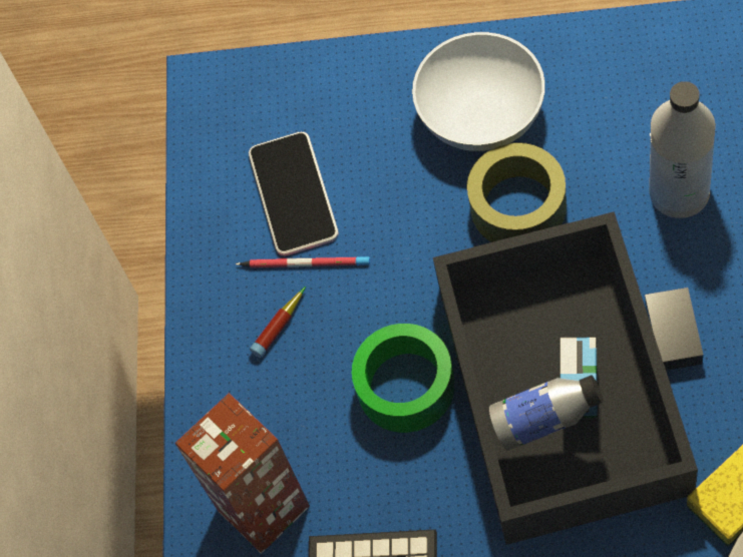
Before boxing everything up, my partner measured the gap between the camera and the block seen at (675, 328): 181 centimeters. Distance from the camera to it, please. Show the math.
Depth = 181.0 cm (given)
No estimate is needed, so the answer is 181.0 cm.
